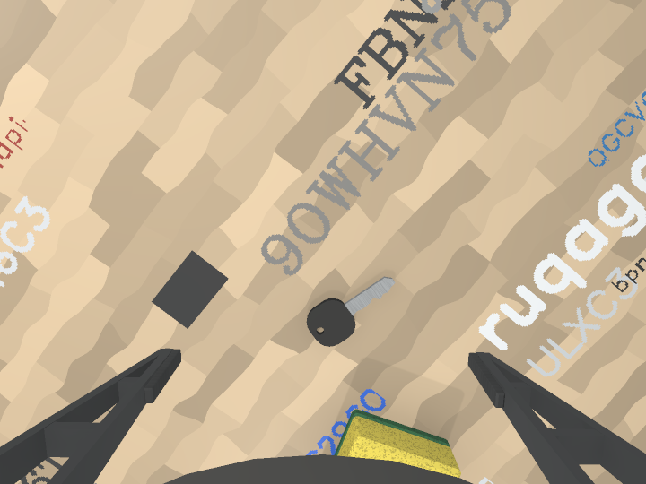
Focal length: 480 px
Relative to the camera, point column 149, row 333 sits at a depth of 253mm.
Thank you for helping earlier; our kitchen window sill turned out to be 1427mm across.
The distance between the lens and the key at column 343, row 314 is 247mm.
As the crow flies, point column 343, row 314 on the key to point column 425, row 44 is 137mm.
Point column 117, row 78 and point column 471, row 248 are 193mm apart.
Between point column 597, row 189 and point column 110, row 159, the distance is 242mm.
